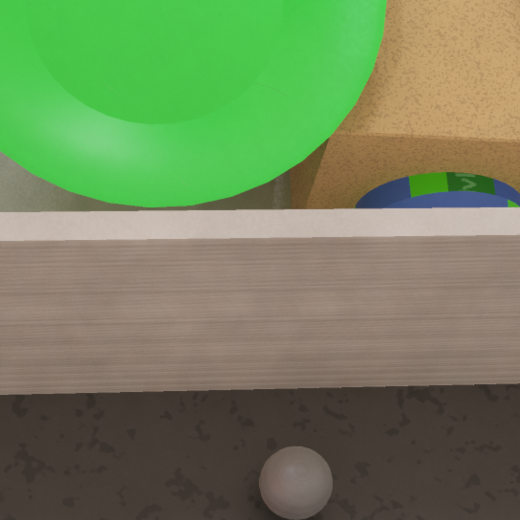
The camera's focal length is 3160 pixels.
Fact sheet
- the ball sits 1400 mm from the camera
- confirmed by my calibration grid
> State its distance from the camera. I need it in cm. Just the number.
140
